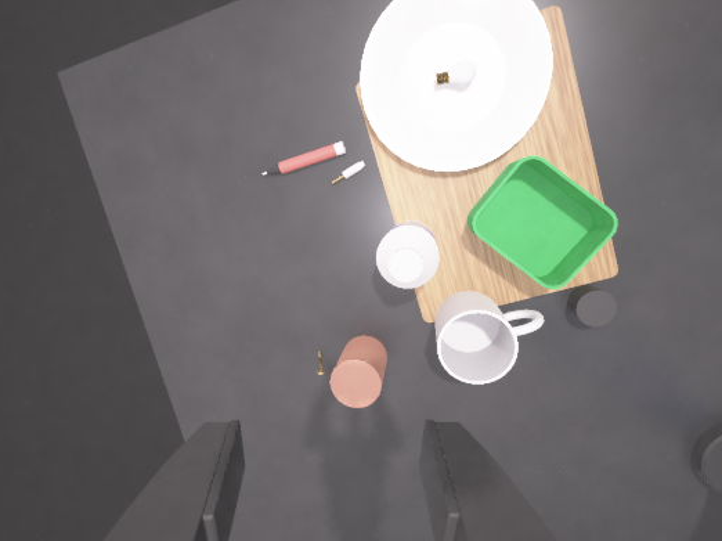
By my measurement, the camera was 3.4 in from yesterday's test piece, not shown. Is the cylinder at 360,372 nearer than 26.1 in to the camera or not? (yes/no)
yes
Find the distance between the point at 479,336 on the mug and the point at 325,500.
13 in
